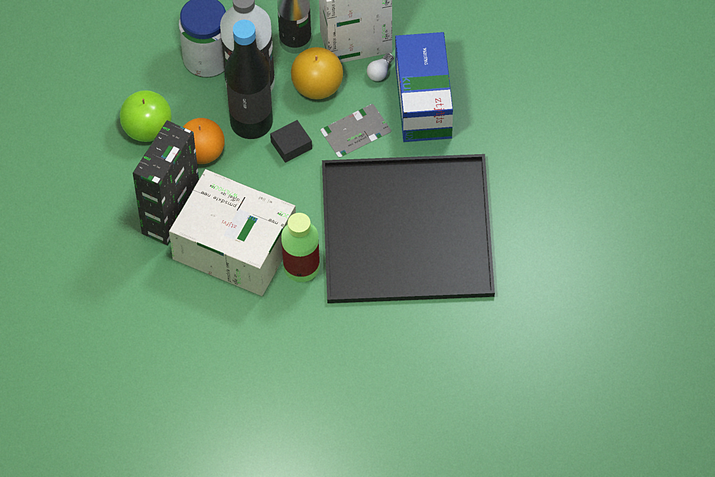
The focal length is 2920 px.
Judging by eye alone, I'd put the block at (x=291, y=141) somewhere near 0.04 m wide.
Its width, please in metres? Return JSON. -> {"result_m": 0.05}
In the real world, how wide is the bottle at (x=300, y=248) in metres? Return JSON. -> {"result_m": 0.05}
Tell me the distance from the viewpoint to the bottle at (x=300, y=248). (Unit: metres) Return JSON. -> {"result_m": 3.9}
